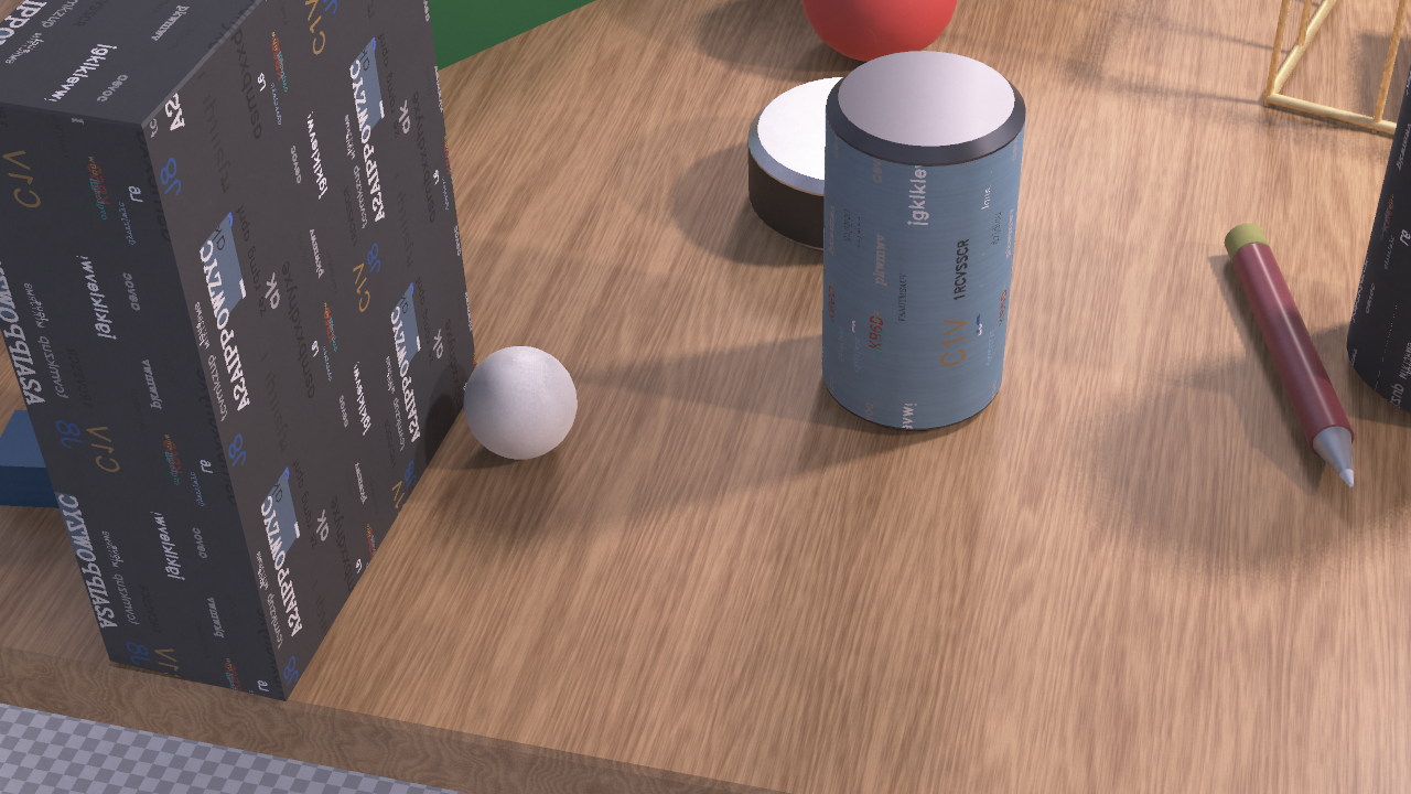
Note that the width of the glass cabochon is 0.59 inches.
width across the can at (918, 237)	2.5 inches
